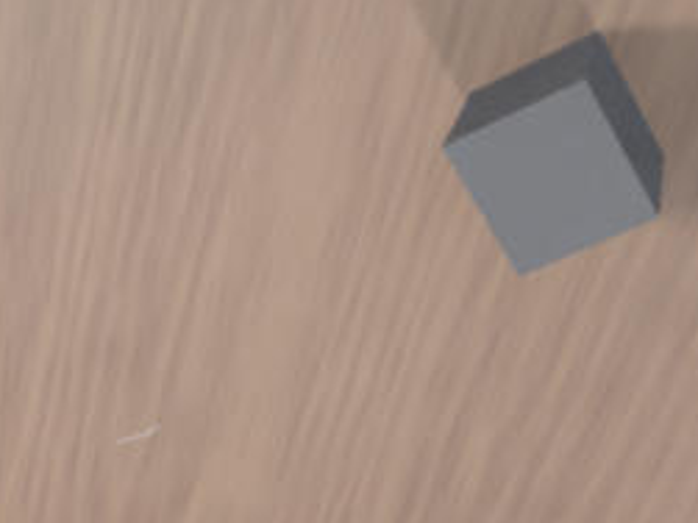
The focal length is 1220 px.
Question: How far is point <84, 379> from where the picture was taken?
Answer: 0.325 m

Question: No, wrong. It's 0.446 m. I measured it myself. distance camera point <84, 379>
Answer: 0.446 m

